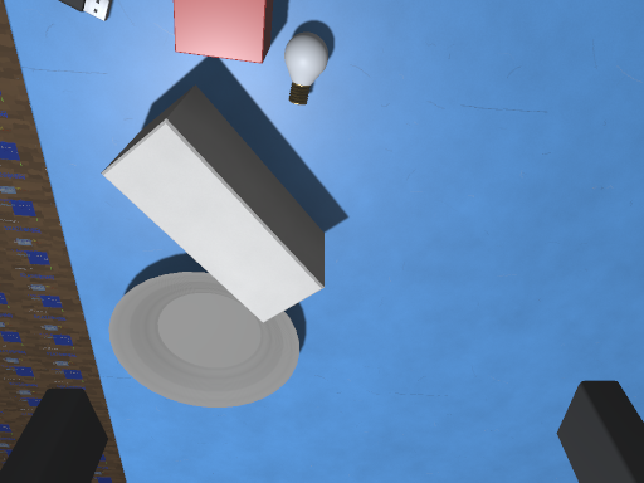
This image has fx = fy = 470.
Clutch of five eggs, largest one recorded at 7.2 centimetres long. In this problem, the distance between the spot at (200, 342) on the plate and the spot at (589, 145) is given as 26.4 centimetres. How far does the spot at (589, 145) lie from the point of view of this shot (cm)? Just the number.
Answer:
24.6
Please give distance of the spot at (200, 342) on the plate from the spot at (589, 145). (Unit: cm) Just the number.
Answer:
26.4
